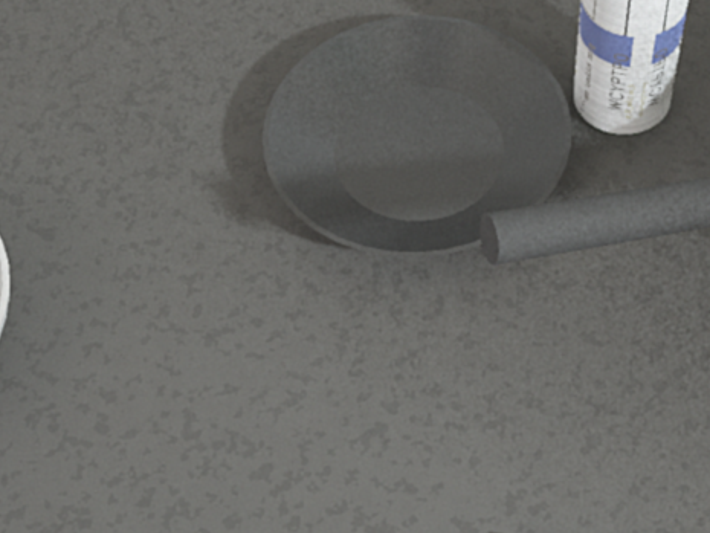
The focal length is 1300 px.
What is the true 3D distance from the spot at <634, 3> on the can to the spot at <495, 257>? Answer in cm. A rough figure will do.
17 centimetres
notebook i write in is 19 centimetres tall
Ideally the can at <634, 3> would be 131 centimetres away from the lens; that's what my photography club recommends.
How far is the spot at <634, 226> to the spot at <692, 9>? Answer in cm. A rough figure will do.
26 centimetres
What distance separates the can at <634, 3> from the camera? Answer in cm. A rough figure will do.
61 centimetres
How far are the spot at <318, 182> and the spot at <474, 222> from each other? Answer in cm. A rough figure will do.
9 centimetres
